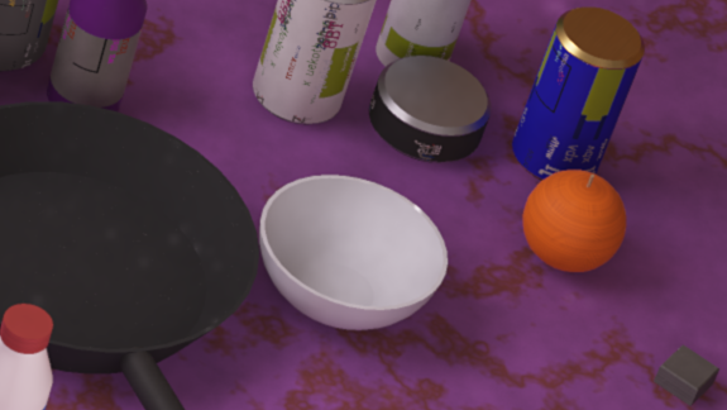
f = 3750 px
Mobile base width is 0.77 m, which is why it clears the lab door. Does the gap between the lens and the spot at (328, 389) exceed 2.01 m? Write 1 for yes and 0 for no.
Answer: 1
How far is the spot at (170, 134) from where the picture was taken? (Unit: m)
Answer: approximately 2.58 m
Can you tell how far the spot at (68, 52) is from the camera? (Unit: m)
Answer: approximately 2.61 m
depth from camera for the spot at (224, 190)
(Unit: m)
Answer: approximately 2.56 m
